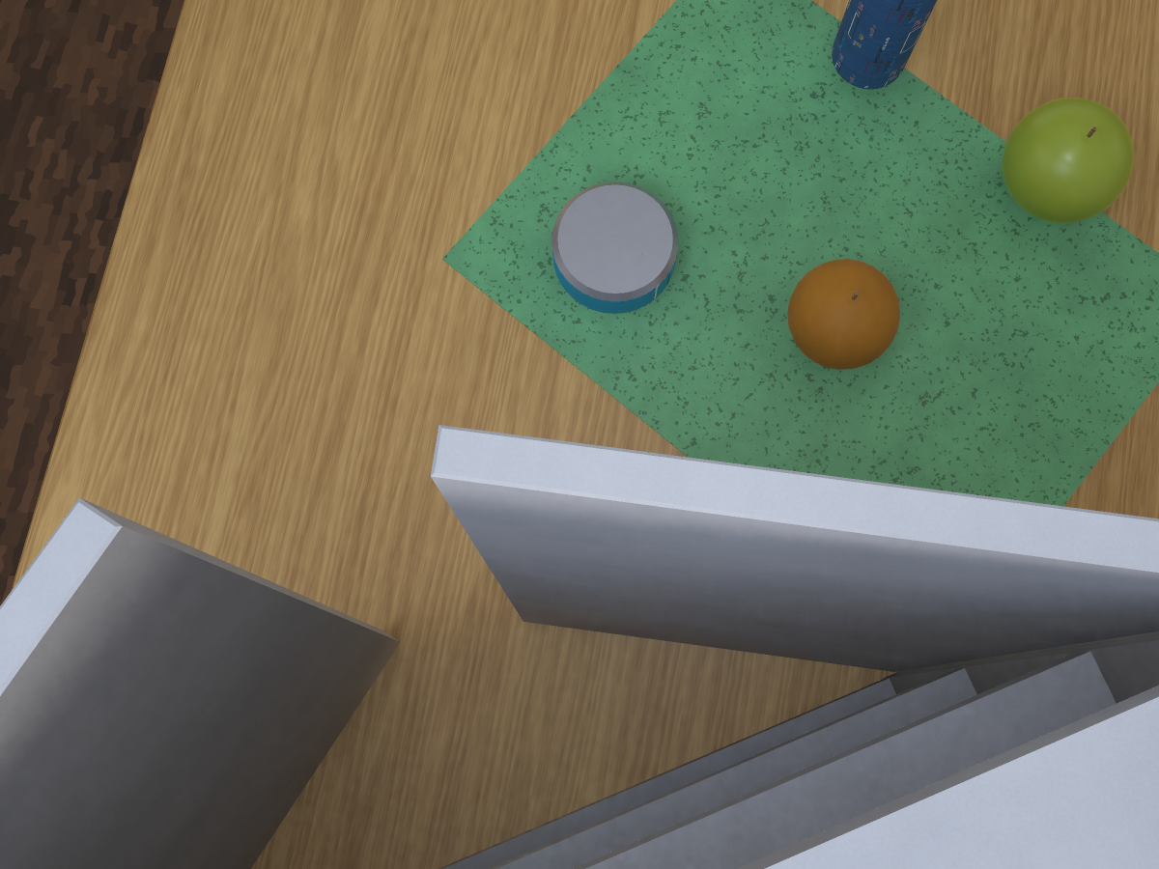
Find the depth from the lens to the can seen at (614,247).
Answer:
85.9cm.
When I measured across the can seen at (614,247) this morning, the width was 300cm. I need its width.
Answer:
300cm can't be right. It looks like about 8.4cm.
